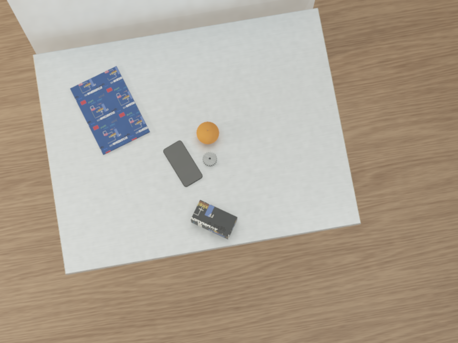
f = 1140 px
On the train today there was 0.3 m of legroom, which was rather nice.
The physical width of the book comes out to 0.17 m.
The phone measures 0.07 m across.
